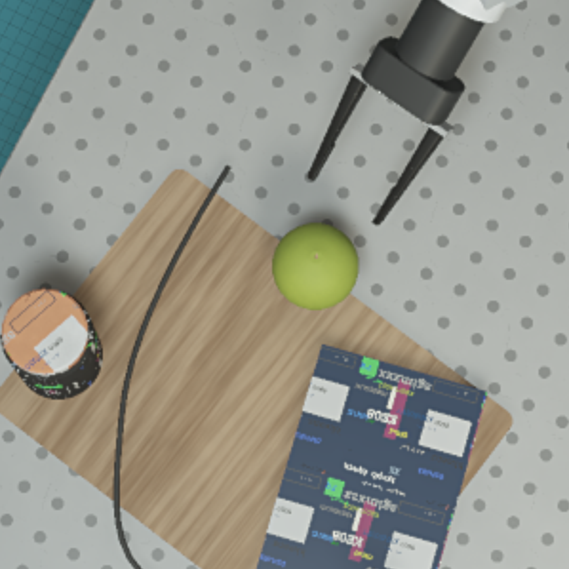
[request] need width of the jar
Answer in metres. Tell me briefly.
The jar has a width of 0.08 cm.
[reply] That 0.08 cm doesn't fit this picture. I'd estimate 0.08 m.
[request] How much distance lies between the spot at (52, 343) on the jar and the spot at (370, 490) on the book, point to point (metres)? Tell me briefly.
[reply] Straight line: 0.33 m.
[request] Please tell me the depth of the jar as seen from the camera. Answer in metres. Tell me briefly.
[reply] It's roughly 1.82 m from the lens.
